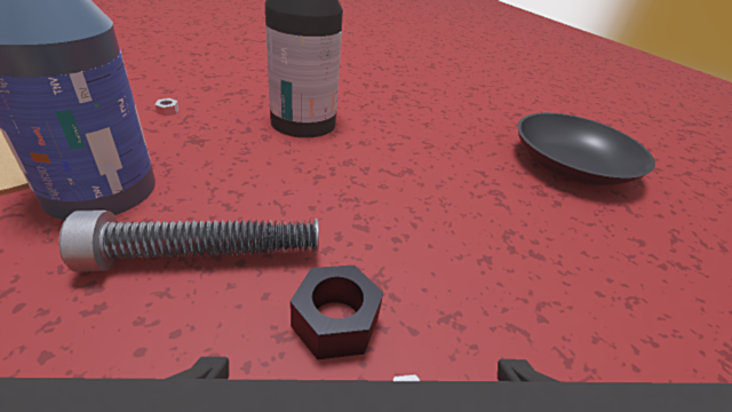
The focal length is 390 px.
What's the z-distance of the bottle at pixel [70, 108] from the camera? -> Approx. 0.2 meters
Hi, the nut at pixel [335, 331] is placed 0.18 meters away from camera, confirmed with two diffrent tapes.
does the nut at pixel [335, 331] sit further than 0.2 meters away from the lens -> No
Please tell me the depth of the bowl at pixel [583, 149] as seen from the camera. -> Approx. 0.39 meters
